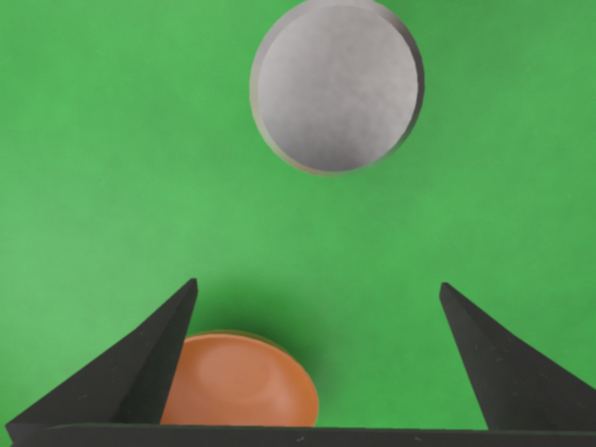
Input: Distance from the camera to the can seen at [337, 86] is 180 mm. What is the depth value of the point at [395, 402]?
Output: 432 mm
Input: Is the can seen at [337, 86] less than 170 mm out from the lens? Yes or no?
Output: no
